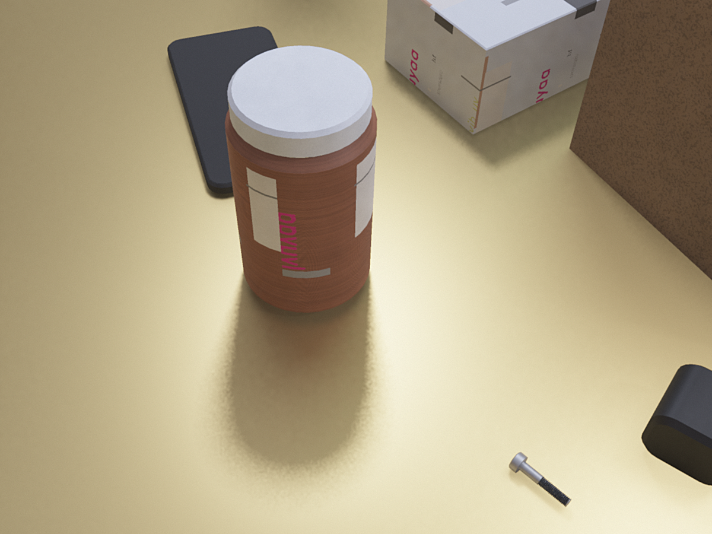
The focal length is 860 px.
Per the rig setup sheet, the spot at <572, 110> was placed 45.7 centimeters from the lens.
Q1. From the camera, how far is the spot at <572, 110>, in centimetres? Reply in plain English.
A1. The stated value is 45.7 centimeters.

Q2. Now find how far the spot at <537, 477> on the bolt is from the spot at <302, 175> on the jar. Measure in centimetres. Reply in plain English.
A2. It comes to 13.9 centimeters.

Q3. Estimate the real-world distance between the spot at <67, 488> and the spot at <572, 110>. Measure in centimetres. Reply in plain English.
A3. It comes to 30.9 centimeters.

